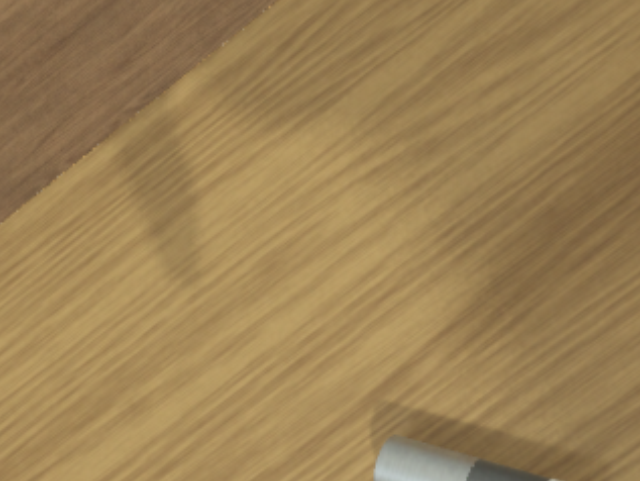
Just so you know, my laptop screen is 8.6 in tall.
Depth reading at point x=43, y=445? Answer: 12.2 in.
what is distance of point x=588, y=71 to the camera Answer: 10.7 in.
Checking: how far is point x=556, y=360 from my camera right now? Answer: 9.9 in.
